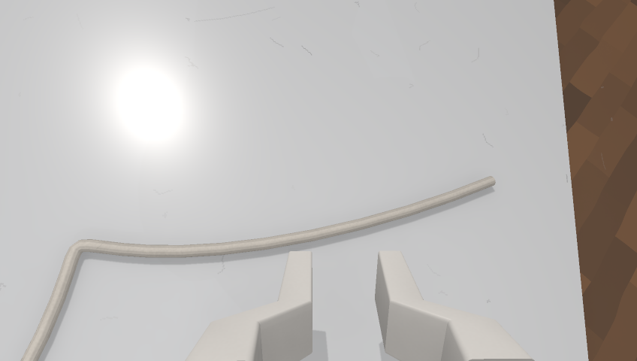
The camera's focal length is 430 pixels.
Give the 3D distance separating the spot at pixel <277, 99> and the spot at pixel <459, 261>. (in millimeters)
I get 102 mm.
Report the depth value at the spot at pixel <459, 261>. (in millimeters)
Looks like 173 mm.
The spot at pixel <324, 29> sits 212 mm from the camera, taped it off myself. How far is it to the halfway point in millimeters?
That would be 106 mm.
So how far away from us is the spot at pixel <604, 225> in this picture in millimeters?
192 mm from the camera.
